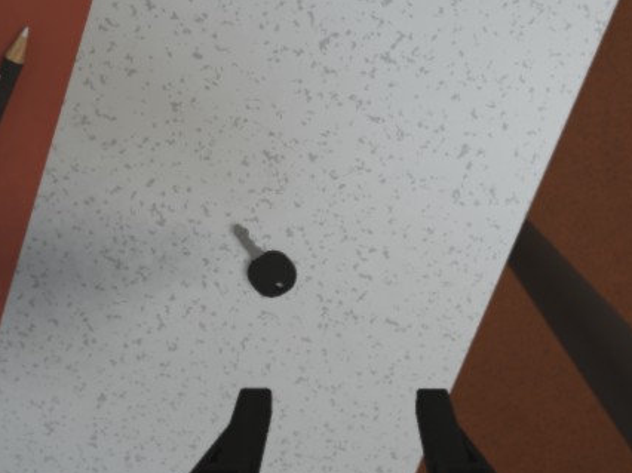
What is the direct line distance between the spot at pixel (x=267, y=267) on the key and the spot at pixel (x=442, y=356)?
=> About 10.3 cm apart.
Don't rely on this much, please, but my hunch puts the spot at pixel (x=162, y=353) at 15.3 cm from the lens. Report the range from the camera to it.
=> I'd estimate 28.1 cm.
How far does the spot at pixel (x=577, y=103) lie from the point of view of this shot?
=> I'd estimate 104.3 cm.
